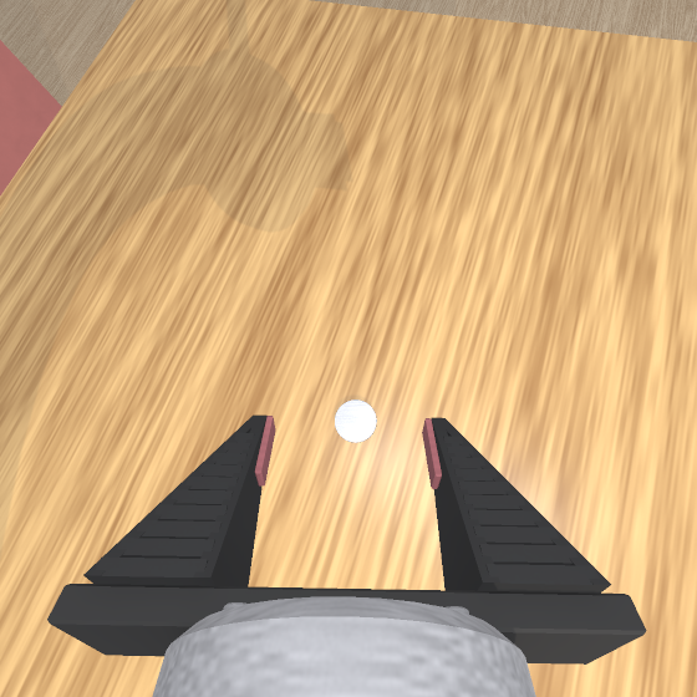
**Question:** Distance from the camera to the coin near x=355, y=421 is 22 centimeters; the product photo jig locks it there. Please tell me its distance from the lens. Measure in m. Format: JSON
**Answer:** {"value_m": 0.22}

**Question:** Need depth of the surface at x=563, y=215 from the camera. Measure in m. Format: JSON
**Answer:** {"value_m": 0.246}

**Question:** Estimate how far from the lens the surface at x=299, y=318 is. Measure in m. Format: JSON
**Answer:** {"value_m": 0.246}

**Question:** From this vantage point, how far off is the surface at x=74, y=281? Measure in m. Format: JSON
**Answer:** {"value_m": 0.276}

